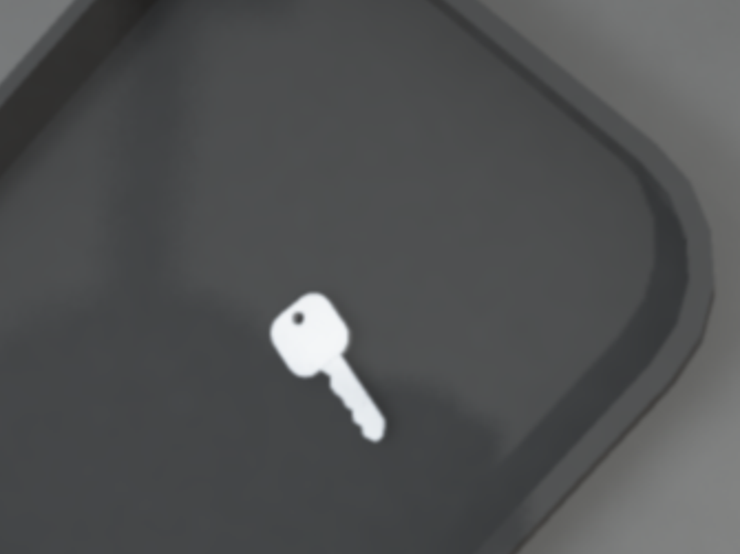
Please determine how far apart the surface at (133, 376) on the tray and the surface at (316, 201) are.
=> They're about 7.1 cm apart.
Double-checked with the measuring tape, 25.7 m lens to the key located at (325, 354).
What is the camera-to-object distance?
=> That 25.7 m doesn't fit this picture. I'd estimate 25.7 cm.
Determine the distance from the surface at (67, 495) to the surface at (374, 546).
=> roughly 9 cm
